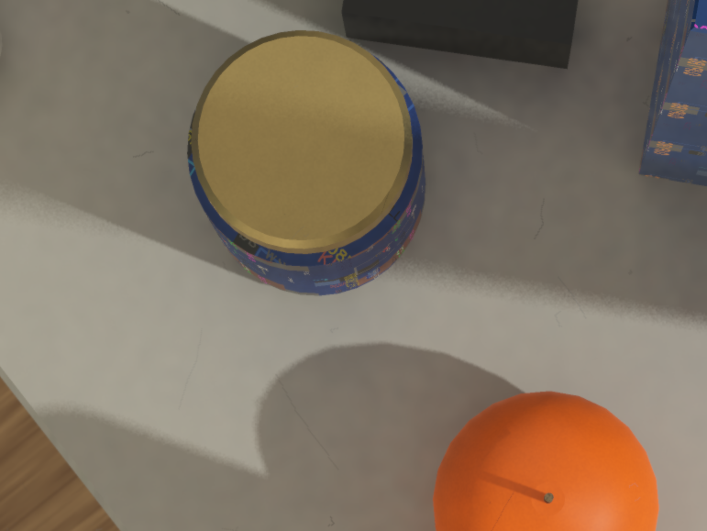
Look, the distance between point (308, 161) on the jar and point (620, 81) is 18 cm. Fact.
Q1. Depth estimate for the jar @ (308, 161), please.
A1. Depth: 112.6 cm.

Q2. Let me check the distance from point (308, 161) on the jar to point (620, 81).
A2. According to the information above, 18 cm.

